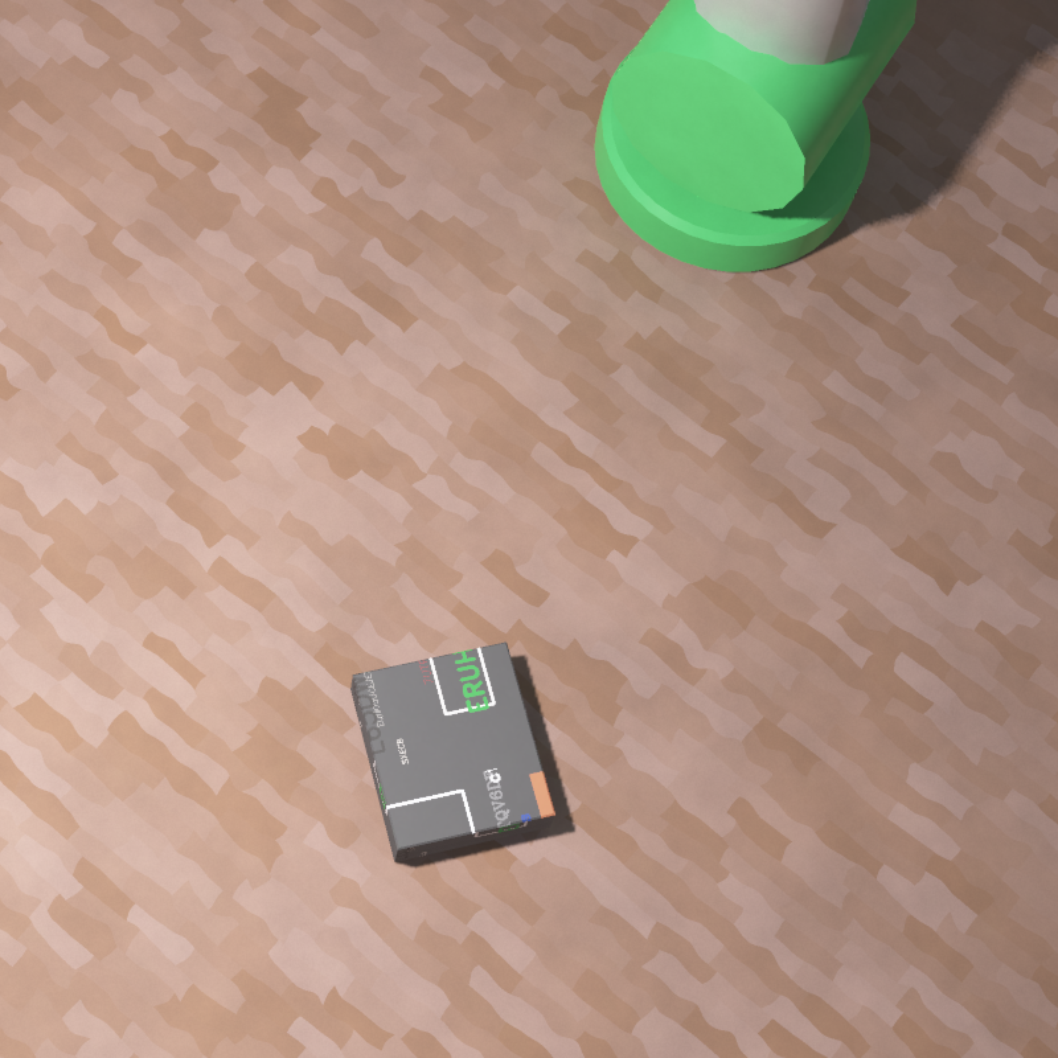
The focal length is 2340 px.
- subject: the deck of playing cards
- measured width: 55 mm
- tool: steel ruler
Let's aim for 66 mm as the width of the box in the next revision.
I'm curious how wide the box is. In reality, the box is 78 mm wide.
